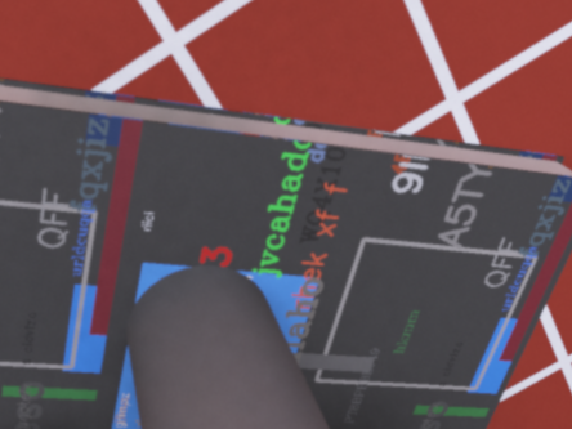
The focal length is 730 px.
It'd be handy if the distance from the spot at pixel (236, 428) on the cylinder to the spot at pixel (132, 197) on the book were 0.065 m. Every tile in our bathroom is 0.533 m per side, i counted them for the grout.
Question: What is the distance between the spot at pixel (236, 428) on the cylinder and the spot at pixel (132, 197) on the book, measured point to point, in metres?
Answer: 0.062

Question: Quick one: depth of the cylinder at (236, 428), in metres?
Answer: 0.13

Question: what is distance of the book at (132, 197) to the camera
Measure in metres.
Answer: 0.166

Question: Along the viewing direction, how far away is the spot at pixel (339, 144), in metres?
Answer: 0.183

